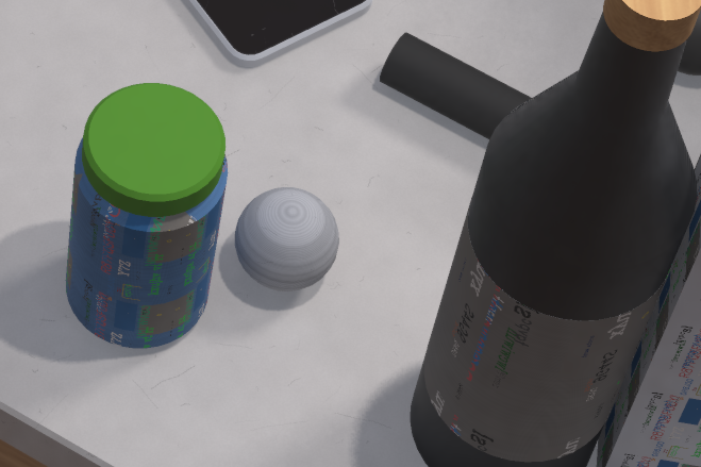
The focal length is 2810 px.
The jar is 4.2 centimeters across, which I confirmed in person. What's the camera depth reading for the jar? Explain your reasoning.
Real span ≈ 4.2 cm (your figure)
Edges: (72, 209), (219, 221)
Apparent span = √((219 - 72)² + (221 - 209)²) = 147 px
Depth = focal length · real span / apparent span = 2810 · 4.2 / 147 = 80.3 cm
